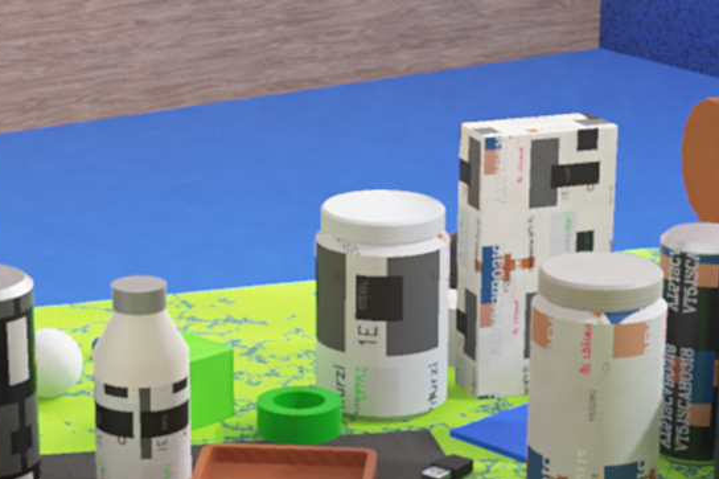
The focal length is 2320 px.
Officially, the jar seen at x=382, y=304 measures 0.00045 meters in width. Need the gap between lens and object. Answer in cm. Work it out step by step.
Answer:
0.00045 meters can't be right, so I'll go by the picture.
True span ≈ 7.9 cm
Endpoints: (316, 306), (447, 306)
Span in the image = 447 - 316 = 131 px
Depth = focal length · true span / span in the image = 2320 · 7.9 / 131 = 139.9 cm
